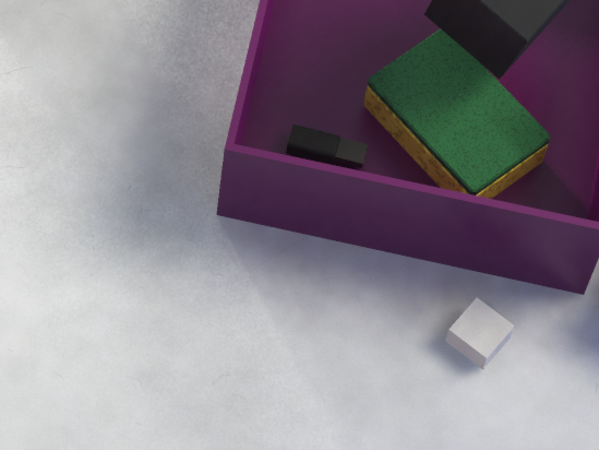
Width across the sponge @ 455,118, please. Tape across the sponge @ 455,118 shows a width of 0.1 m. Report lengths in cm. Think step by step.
Physical size ~ 10.0 cm (as stated)
Answer: 10.0 cm
